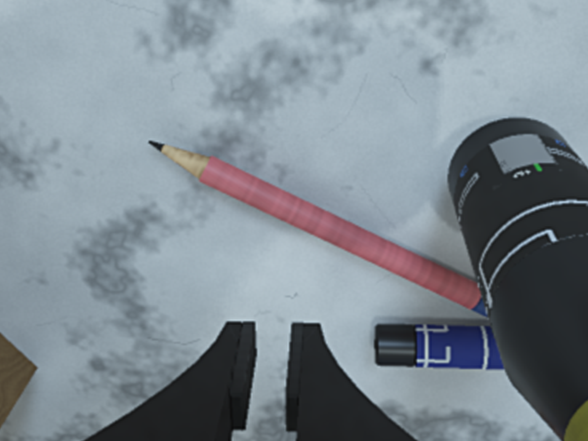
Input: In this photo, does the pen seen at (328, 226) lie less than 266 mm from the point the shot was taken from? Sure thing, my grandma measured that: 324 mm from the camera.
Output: no
